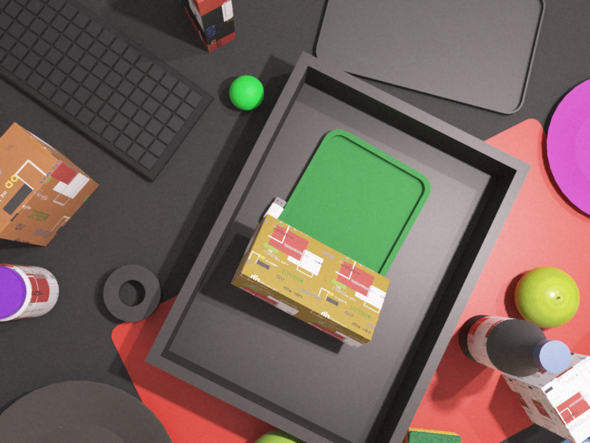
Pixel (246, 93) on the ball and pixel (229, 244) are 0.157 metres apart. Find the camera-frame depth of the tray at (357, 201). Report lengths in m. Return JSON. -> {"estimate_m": 0.776}
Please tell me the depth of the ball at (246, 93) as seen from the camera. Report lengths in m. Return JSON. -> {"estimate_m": 0.751}
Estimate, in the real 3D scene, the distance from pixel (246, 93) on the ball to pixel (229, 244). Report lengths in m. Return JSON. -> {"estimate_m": 0.157}
